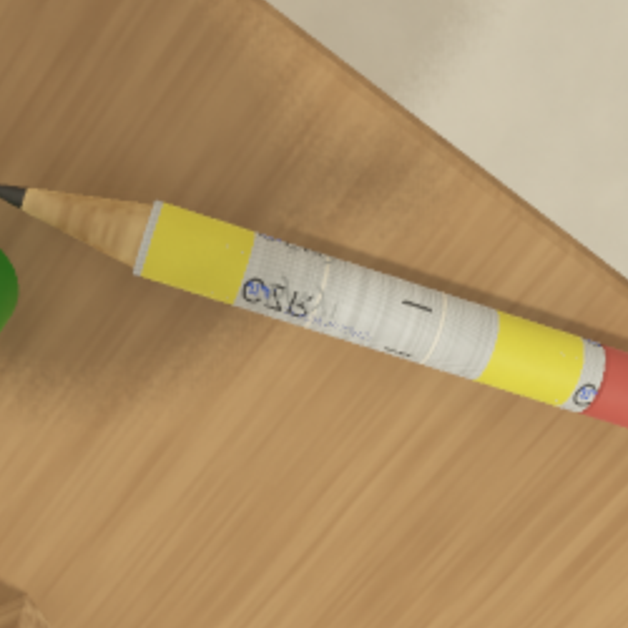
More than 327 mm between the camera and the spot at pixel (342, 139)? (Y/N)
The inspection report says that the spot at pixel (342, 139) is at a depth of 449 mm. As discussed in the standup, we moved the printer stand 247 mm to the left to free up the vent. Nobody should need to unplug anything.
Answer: Y
